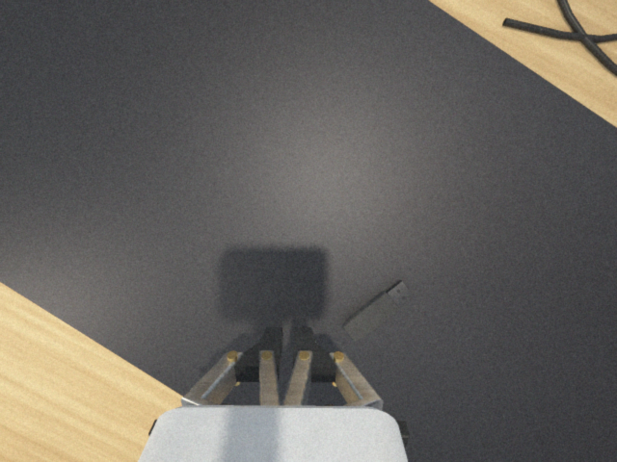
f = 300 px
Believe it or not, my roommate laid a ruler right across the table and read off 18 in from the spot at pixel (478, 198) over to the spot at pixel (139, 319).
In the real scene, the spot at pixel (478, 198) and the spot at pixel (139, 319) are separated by 18 in, point to point.
